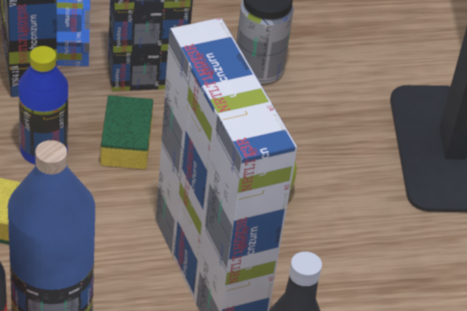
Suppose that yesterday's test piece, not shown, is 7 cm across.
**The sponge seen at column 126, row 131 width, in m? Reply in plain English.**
0.06 m or so.

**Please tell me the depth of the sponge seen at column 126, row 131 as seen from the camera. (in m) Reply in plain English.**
Around 1.85 m.

